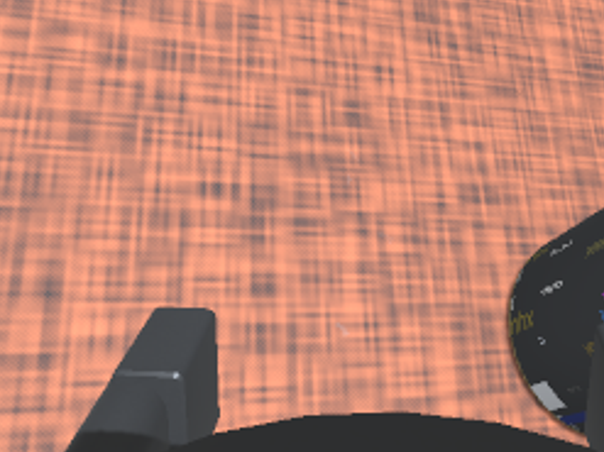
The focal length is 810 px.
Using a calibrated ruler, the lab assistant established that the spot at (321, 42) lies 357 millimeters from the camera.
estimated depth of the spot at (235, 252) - 317 millimeters.
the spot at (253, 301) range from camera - 313 millimeters.
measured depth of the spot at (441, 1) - 381 millimeters.
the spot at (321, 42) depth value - 357 millimeters.
